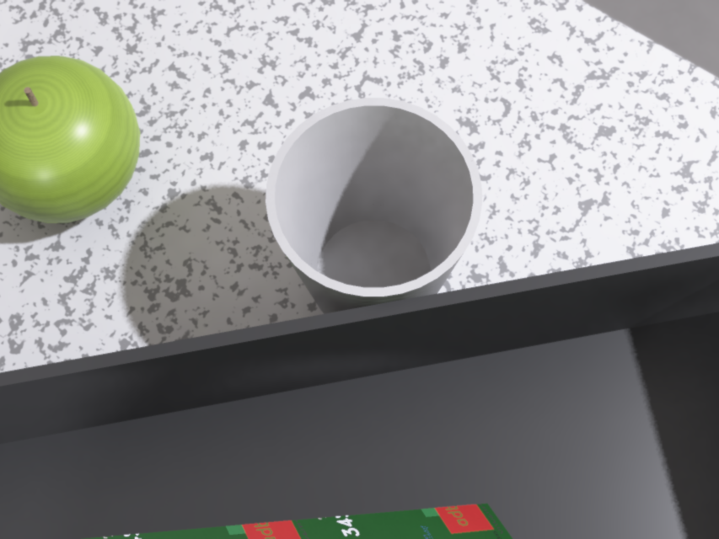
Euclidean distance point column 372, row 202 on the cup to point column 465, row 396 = 0.08 meters
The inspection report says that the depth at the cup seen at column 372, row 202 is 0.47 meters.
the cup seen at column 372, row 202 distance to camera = 0.47 meters
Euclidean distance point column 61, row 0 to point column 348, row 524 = 0.28 meters
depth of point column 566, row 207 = 0.49 meters
